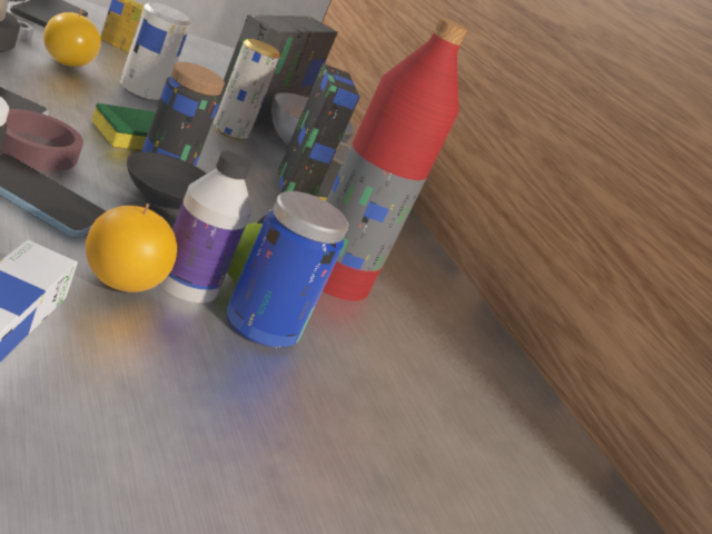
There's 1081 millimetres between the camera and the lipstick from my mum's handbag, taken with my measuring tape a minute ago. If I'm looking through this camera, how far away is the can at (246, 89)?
1256 millimetres.
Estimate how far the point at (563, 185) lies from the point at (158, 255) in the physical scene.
504 millimetres.
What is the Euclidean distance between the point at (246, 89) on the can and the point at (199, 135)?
203 millimetres.
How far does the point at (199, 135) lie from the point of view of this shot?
1077 millimetres.
